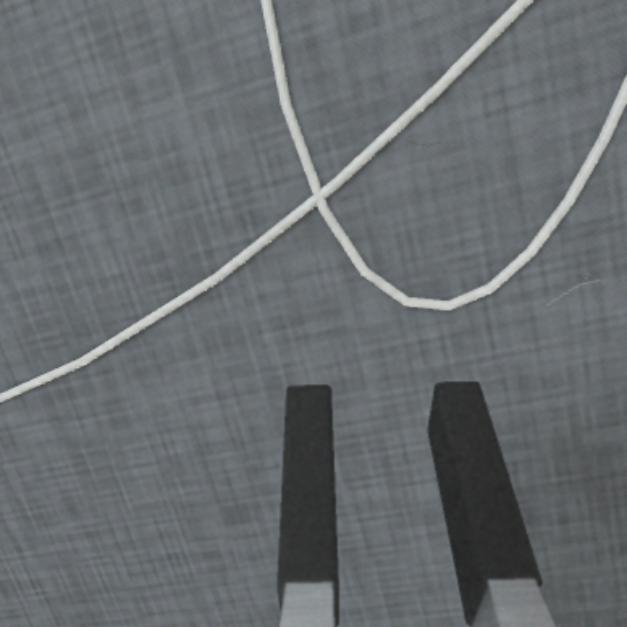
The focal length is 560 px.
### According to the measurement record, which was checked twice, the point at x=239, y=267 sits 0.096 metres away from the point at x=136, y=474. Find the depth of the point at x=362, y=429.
0.201 metres

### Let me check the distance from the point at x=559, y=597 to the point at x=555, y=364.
0.093 metres

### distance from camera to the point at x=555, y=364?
0.186 metres

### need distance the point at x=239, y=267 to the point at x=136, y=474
0.096 metres

